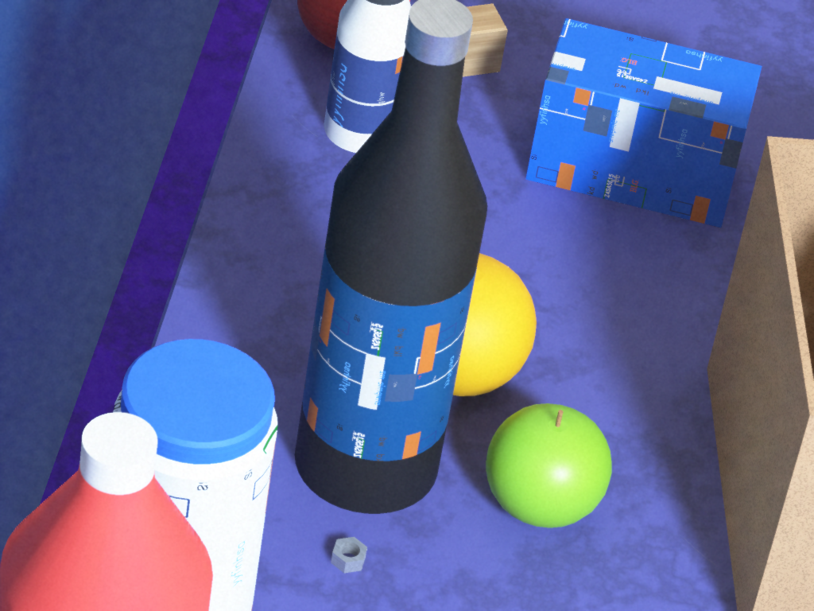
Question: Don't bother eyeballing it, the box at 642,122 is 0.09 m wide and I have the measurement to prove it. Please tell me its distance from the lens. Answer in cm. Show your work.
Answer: Actual size ≈ 9.0 cm, as given
Endpoints: (542, 97), (741, 146)
Size in the image = √((741 − 542)² + (146 − 97)²) = 205 px
Focal length ≈ 3480 px
Distance = focal length × actual size / size in the image = 3480 × 9.0 / 205 = 152.8 cm
